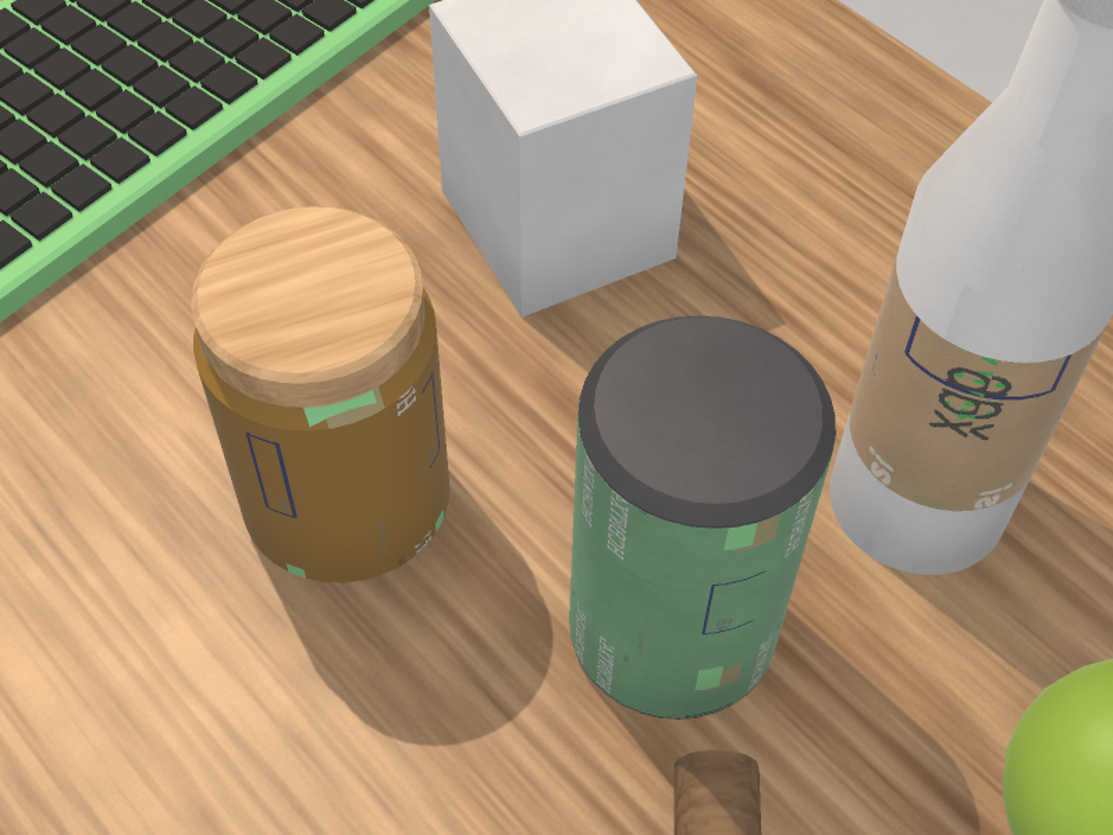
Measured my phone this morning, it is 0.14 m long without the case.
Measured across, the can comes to 0.063 m.
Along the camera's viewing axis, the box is 0.487 m out.
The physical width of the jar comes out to 0.067 m.
